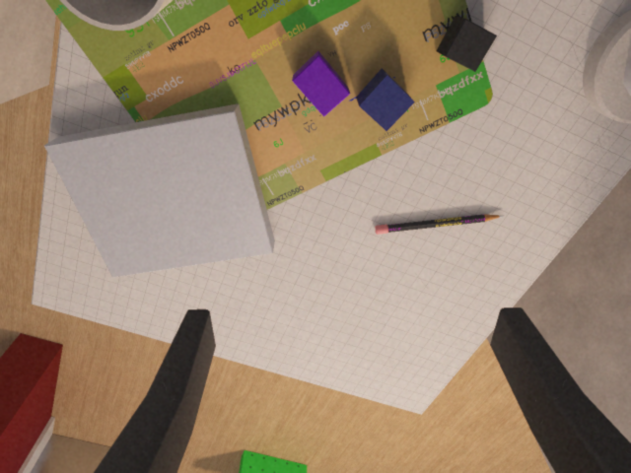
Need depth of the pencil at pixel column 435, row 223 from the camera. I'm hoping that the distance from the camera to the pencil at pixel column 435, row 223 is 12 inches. 16.6 inches
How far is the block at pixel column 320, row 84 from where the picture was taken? 13.3 inches
